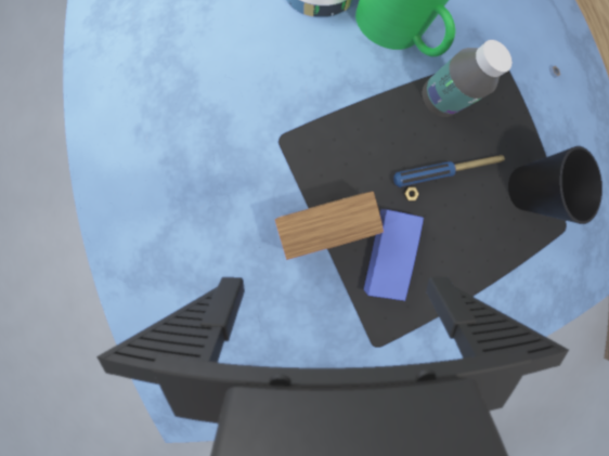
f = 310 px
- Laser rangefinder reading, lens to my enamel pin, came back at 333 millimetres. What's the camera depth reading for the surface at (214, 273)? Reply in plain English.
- In camera coordinates, the surface at (214, 273) has a depth of 325 millimetres.
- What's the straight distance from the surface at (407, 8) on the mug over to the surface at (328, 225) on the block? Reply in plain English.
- The direct distance between the surface at (407, 8) on the mug and the surface at (328, 225) on the block works out to 217 millimetres.
